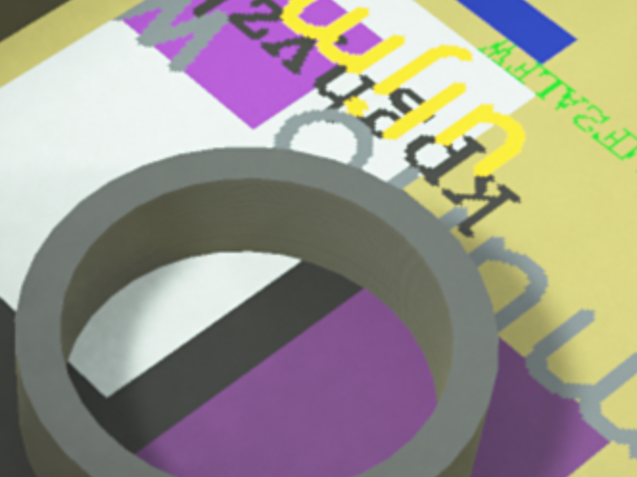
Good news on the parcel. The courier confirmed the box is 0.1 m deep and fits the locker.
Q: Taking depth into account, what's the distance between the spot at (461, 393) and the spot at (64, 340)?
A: Approximately 0.08 m.
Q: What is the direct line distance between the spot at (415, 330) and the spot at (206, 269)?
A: Approximately 0.046 m.
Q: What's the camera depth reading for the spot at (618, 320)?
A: Approximately 0.46 m.
